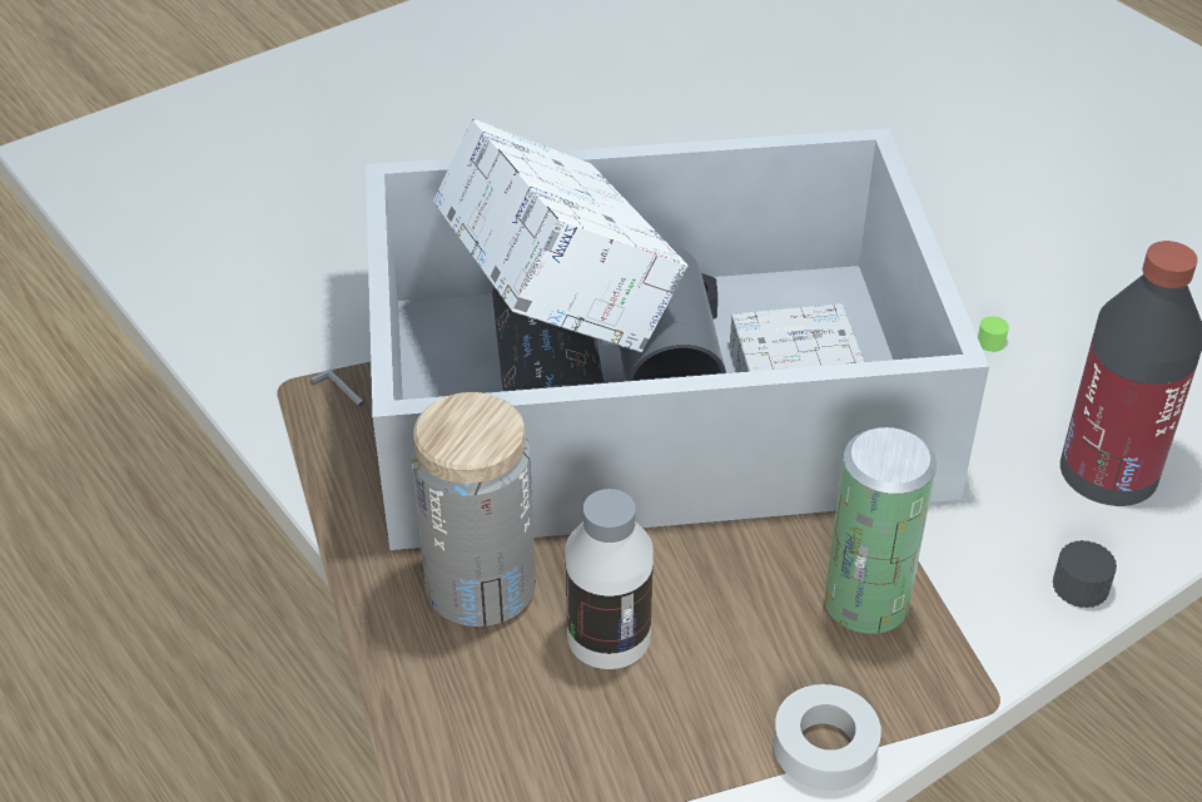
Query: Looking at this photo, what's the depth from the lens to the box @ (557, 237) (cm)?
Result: 102.7
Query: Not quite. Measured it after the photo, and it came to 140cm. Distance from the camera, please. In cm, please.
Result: 140
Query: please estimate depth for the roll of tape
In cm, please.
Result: 130.4
